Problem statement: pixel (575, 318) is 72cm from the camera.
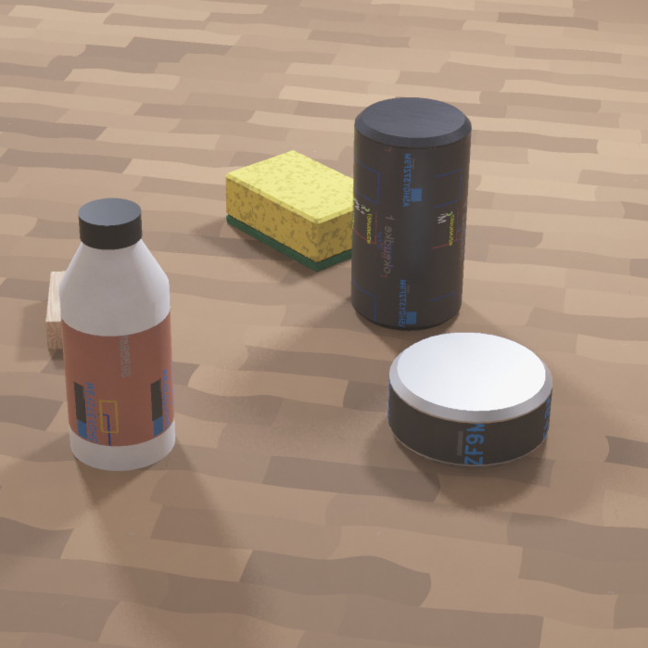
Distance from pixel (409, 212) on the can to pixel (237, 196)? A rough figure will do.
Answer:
about 13cm
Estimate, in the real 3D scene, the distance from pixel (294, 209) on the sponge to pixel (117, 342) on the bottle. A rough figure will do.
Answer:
about 18cm
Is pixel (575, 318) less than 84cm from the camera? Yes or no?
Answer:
yes
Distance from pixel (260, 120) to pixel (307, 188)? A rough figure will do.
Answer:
about 14cm
